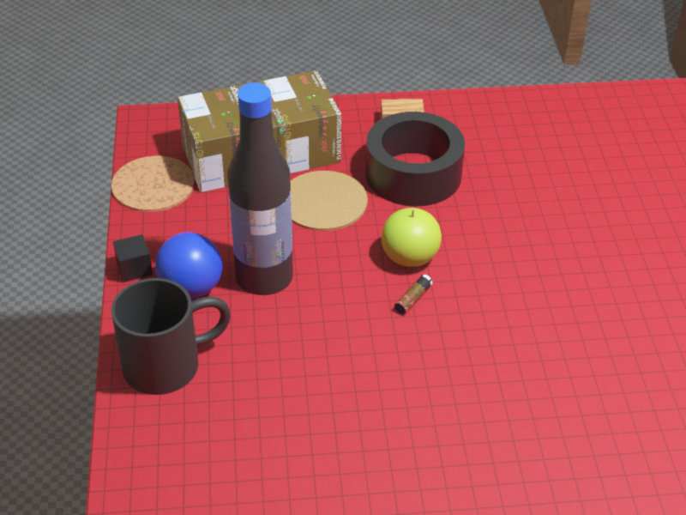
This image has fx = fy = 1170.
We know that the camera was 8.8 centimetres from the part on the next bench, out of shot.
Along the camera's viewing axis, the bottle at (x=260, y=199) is 110 centimetres out.
